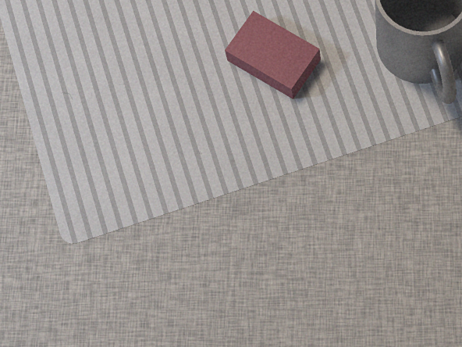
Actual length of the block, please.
0.065 meters
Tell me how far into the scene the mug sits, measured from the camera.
1.206 meters
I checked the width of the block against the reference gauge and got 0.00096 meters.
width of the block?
That 0.00096 meters doesn't fit this picture. I'd estimate 0.043 meters.
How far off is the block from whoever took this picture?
1.174 meters
